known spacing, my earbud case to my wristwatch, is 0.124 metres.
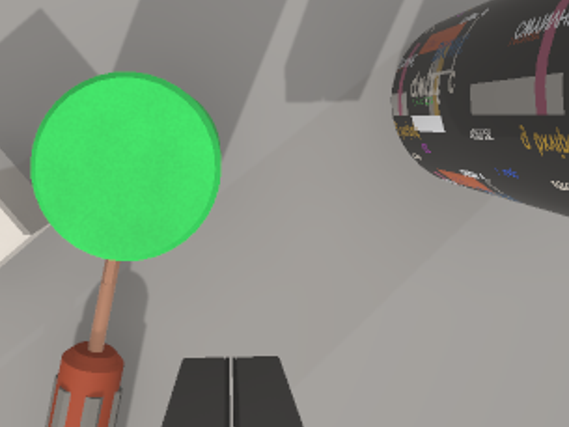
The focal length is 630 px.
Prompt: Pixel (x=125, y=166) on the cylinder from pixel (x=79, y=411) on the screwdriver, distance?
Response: Going straight from pixel (x=125, y=166) on the cylinder to pixel (x=79, y=411) on the screwdriver covers 0.086 metres.

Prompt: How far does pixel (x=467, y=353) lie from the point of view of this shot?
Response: Pixel (x=467, y=353) sits 0.213 metres from the camera.

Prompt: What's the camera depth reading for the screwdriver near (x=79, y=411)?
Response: The distance between the lens and the screwdriver near (x=79, y=411) is 0.183 metres.

